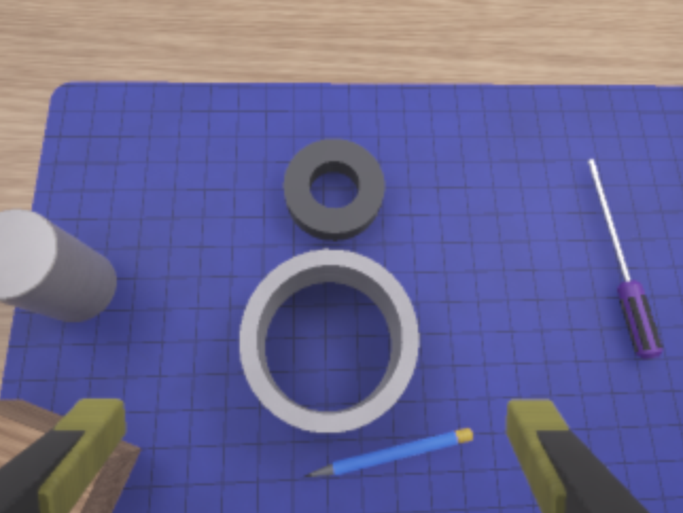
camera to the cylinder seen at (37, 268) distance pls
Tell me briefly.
I'd estimate 26.1 cm.

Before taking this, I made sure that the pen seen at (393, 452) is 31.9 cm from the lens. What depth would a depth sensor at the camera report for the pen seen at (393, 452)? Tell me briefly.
It's 31.9 cm away.

